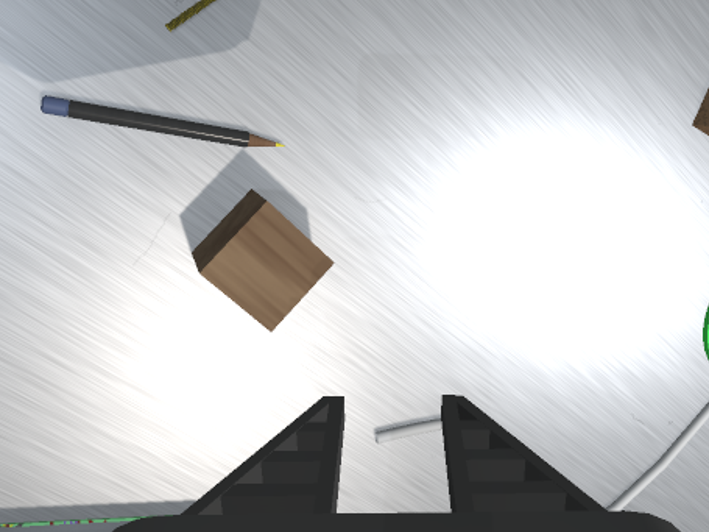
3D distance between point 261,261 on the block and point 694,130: 11 inches.
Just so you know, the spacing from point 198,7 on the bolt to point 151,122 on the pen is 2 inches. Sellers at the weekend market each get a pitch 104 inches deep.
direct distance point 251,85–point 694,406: 13 inches.
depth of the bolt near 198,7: 11 inches.
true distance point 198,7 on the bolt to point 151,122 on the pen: 2 inches.
